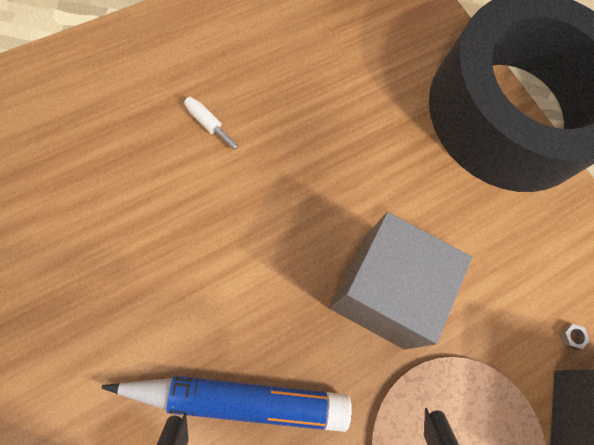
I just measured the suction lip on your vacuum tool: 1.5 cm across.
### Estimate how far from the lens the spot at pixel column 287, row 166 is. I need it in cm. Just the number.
30.1

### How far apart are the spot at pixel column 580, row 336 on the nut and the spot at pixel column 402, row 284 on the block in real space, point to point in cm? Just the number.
13.1

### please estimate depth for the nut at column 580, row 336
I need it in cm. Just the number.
28.6

